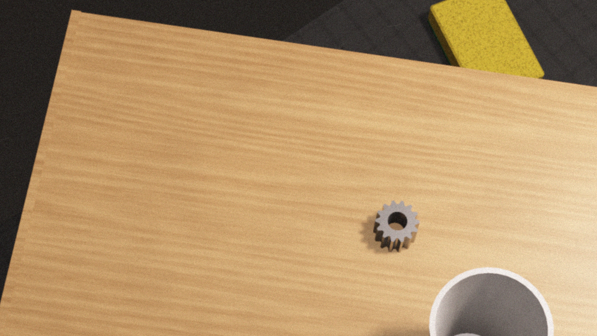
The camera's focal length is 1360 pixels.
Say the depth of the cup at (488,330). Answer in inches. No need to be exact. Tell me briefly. 32 inches from the camera.
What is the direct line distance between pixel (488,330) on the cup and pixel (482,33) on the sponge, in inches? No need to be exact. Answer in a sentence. They're about 22 inches apart.
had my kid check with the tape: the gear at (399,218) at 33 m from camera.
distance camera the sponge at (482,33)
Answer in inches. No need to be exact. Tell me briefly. Approximately 52 inches.
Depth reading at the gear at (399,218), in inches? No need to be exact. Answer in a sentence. I think there's been a mix-up: it looks like 33 inches, not 33 m.
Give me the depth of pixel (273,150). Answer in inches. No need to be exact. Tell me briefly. Estimated at 34 inches.
